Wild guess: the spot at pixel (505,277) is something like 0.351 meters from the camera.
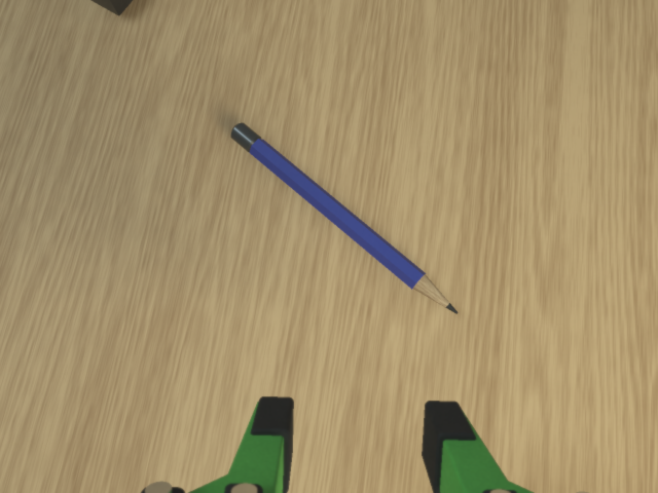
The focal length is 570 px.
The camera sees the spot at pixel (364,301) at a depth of 0.219 meters.
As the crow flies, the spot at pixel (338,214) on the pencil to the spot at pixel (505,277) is 0.069 meters.
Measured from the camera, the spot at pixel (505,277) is 0.219 meters away.
